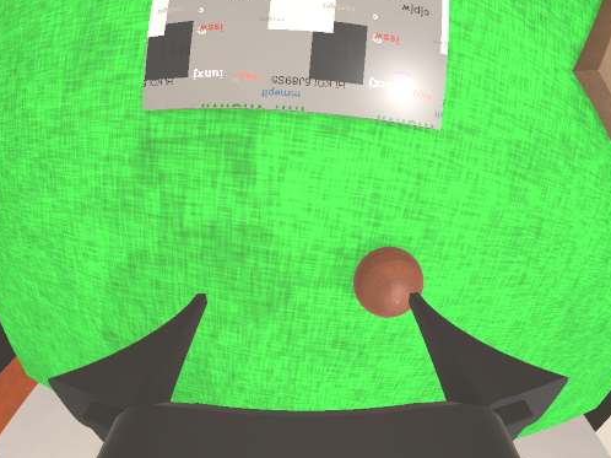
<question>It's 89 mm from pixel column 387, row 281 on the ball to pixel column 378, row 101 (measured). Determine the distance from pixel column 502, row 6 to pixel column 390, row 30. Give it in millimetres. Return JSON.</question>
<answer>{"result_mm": 93}</answer>
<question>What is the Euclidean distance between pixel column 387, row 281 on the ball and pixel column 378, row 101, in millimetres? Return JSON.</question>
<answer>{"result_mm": 89}</answer>
